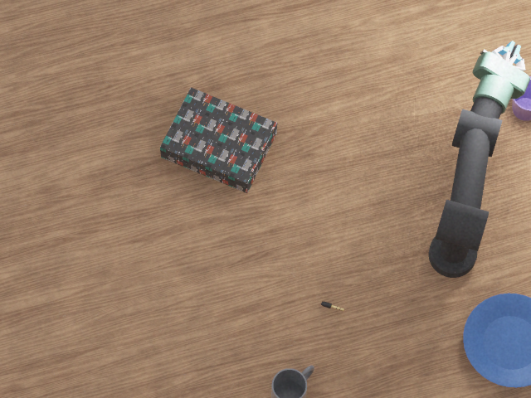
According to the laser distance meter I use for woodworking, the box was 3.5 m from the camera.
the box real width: 0.2 m
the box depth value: 3.5 m
